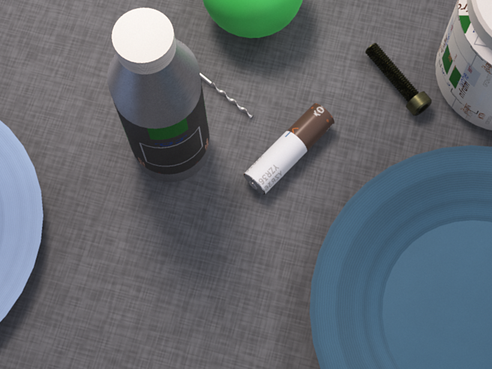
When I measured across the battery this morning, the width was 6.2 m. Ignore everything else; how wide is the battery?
That 6.2 m doesn't fit this picture. I'd estimate 0.02 m.
